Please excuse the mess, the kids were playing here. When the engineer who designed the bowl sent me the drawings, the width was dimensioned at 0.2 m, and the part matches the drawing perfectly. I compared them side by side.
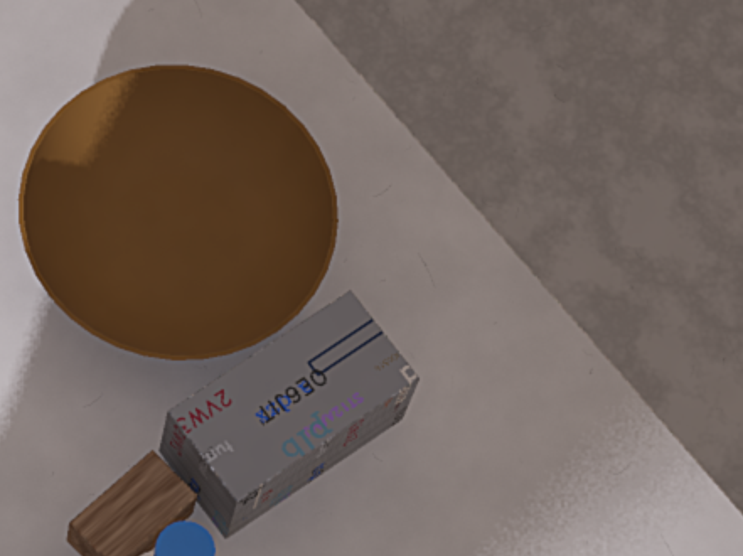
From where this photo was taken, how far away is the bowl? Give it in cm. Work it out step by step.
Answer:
Actual size = 20.0 cm, as given
Endpoints: (19, 212), (337, 212)
Size in the image = 337 - 19 = 318 px
Focal length ≈ 3230 px
Distance from the camera = focal length * actual size / size in the image = 3230 * 20.0 / 318 = 203.1 cm
